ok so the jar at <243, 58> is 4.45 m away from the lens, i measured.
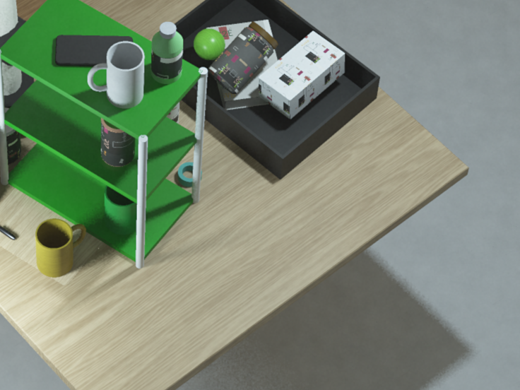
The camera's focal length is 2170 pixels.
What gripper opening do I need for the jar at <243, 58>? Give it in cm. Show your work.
Distance from the camera ≈ 445.0 cm (as stated)
Opposite edges: (229, 44), (257, 70)
Size in pixels = √((257 − 229)² + (70 − 44)²) = 38 px
True size = distance from the camera × size in pixels / focal length = 445.0 × 38 / 2170 = 7.8 cm
